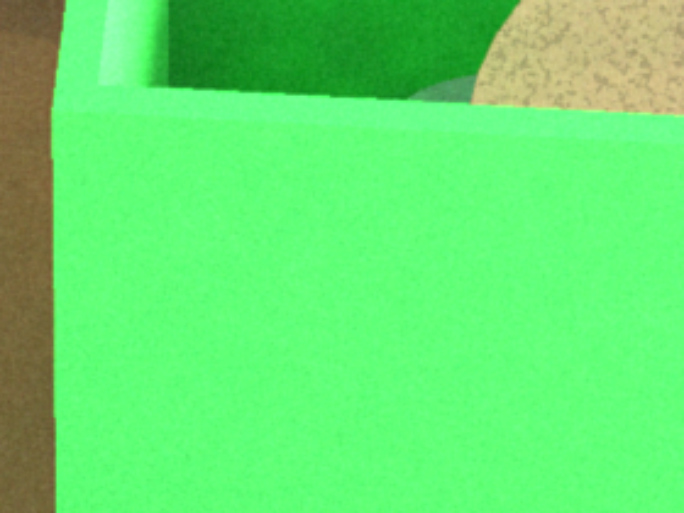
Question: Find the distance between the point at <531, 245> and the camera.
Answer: around 37.5 inches

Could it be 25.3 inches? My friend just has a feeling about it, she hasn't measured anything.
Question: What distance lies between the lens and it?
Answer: around 37.5 inches

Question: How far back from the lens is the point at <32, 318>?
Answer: around 45 inches

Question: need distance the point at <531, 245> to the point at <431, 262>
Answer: around 0.7 inches

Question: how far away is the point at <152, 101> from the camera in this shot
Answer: around 36.9 inches

